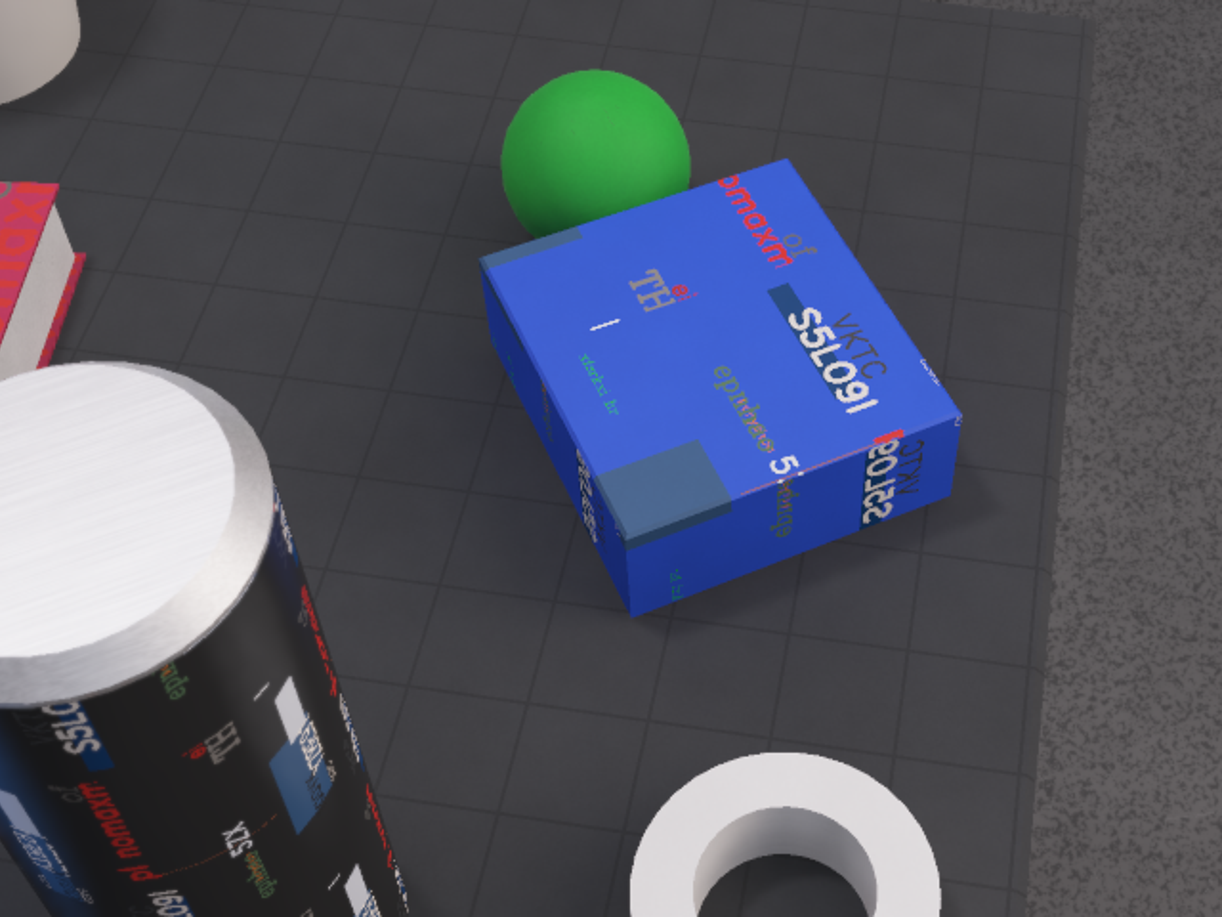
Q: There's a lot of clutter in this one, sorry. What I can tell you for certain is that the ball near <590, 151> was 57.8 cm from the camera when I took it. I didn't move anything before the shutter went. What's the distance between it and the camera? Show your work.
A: Depth ≈ 57.8 cm (your figure)
Answer: 57.8 cm
